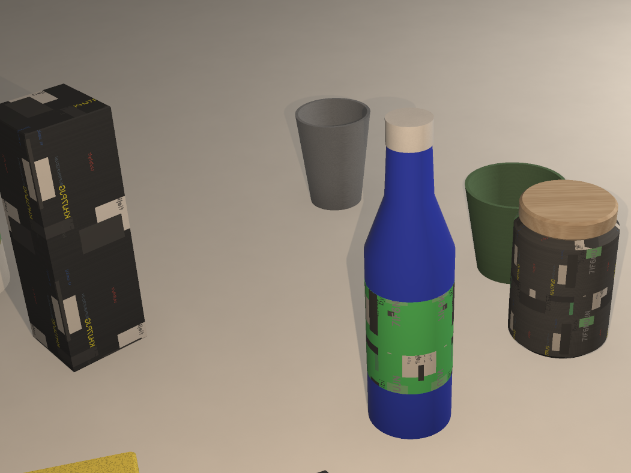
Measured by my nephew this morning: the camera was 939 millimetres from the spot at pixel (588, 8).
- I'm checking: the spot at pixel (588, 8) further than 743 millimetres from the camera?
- yes
